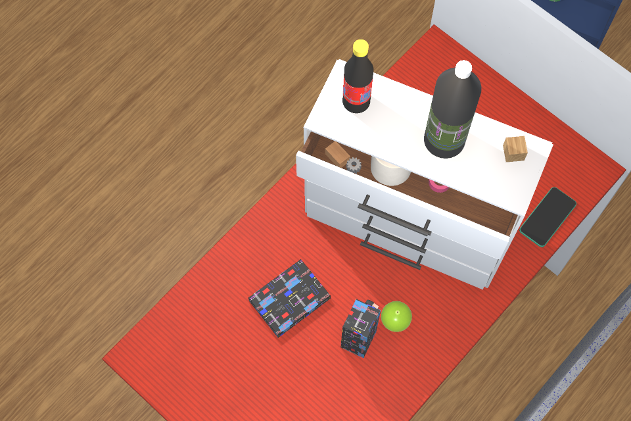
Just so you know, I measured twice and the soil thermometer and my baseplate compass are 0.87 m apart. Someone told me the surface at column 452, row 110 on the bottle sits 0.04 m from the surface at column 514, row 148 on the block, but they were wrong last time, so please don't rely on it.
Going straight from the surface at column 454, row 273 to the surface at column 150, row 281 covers 1.31 m.
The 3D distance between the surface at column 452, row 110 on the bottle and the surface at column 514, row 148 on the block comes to 0.23 m.
